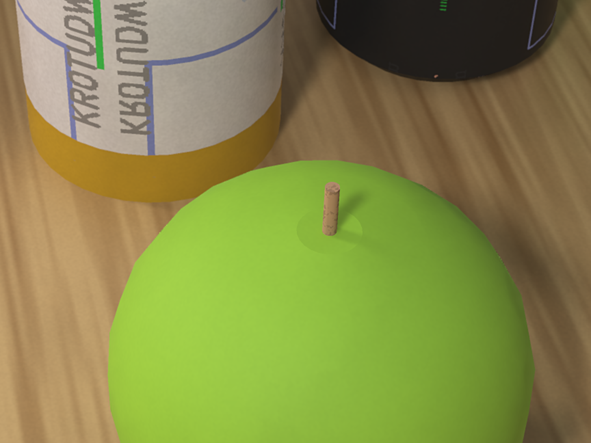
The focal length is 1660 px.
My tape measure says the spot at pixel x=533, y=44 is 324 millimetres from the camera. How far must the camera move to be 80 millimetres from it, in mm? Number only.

244

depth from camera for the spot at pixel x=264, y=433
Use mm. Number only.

209

